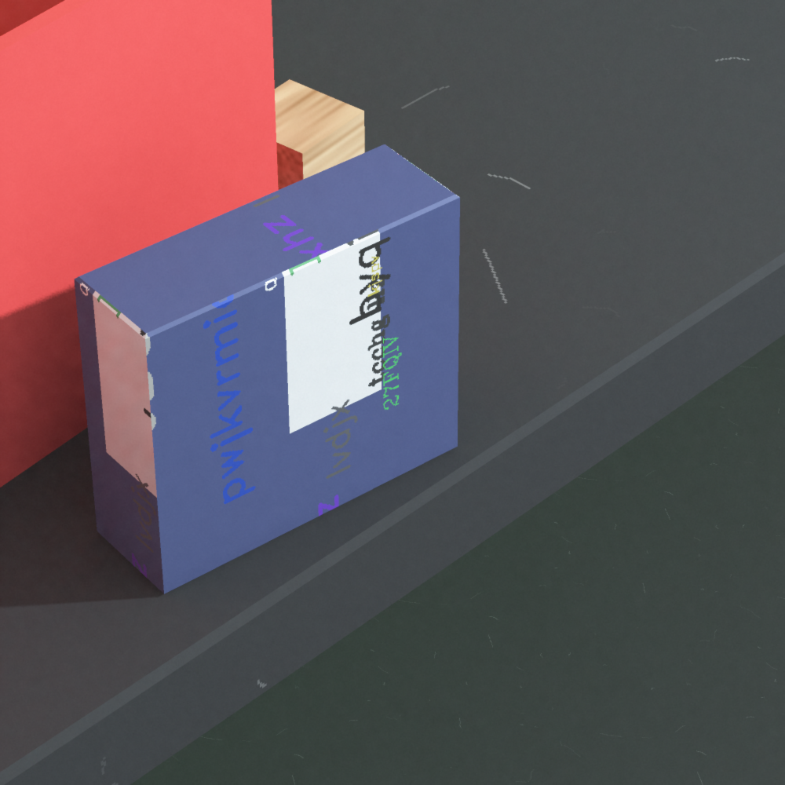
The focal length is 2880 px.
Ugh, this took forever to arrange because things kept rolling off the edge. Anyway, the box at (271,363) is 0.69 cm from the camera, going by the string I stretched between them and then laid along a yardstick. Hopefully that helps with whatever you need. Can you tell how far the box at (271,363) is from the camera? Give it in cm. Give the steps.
0.69 cm can't be right, so I'll go by the picture.
Physical size ~ 9.7 cm
Edge pixels: (89, 448), (459, 289)
Size in pixels = sqrt((459 - 89)**2 + (448 - 289)**2) = 403 px
Depth = focal length * physical size / size in pixels = 2880 * 9.7 / 403 = 69.3 cm
